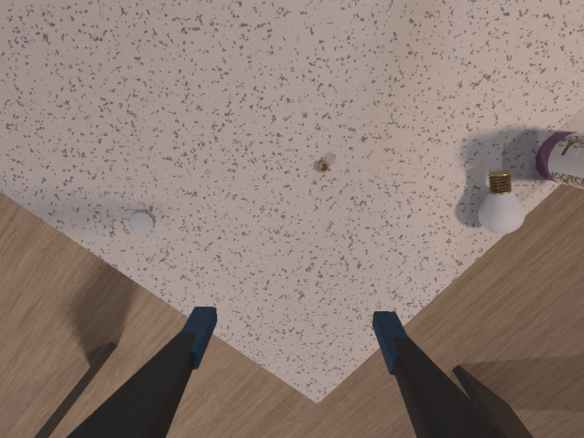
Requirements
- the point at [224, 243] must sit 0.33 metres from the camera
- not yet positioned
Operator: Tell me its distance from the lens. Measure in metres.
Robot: The camera is 0.32 metres from the point at [224, 243].
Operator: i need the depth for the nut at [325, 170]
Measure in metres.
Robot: 0.29 metres, roughly.
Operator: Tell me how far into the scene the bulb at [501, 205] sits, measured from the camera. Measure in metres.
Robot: 0.28 metres from the camera.
